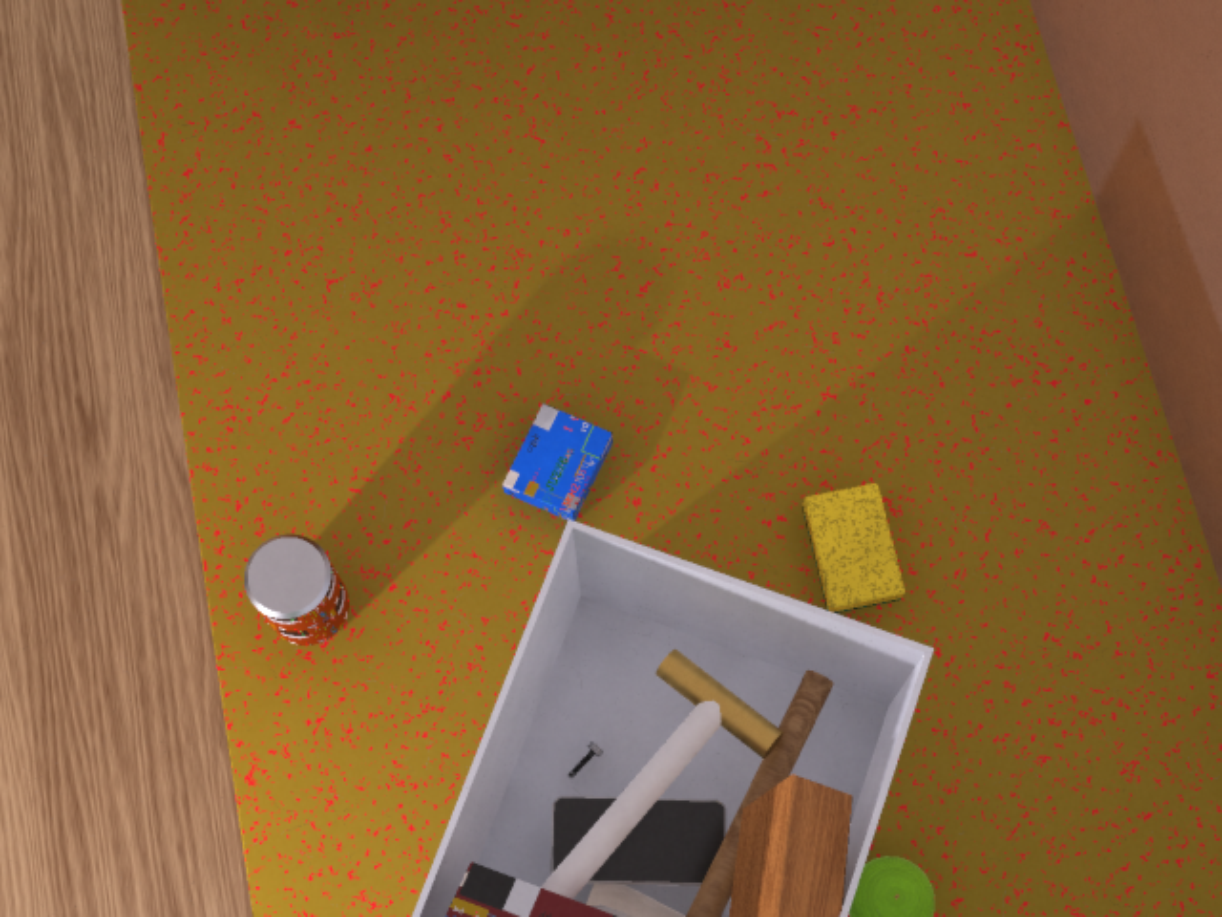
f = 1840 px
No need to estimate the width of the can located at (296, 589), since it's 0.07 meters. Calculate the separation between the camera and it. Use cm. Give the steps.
Real size = 7.0 cm (as stated)
Opposite edges: (261, 613), (333, 565)
Apparent size = √((333 − 261)² + (613 − 565)²) = 87 px
Depth = focal length × real size ÷ apparent size = 1840 × 7.0 ÷ 87 = 148.0 cm
